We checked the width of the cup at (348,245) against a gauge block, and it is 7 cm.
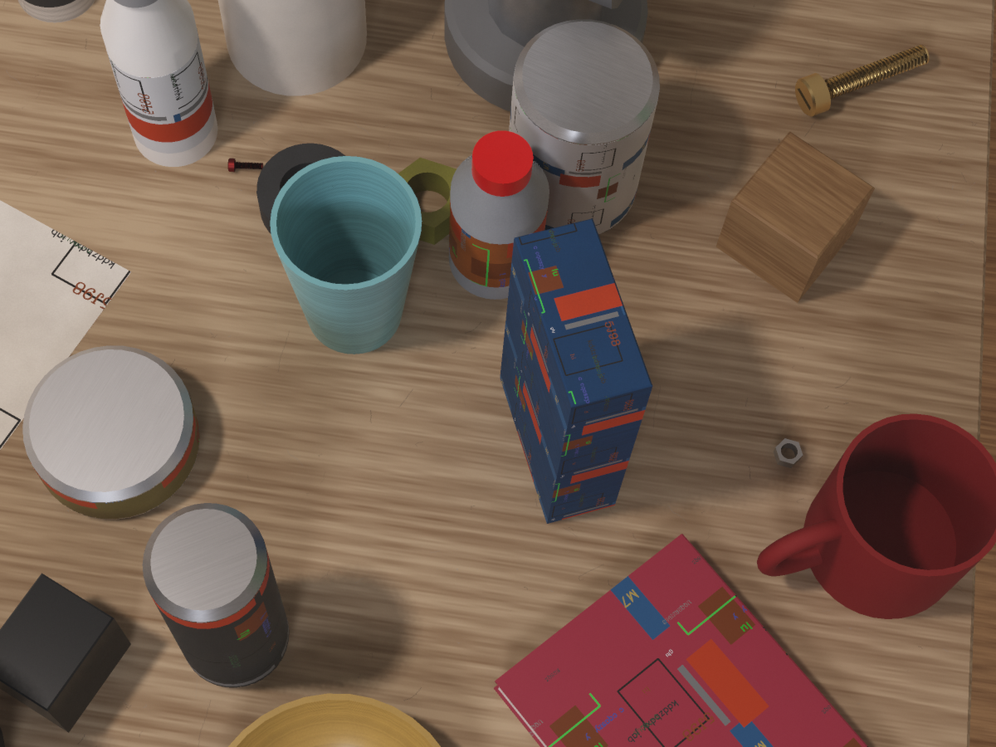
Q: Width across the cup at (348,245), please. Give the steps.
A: True size = 7.0 cm (your figure)
There's nothing to calculate: the width is 7.0 cm.
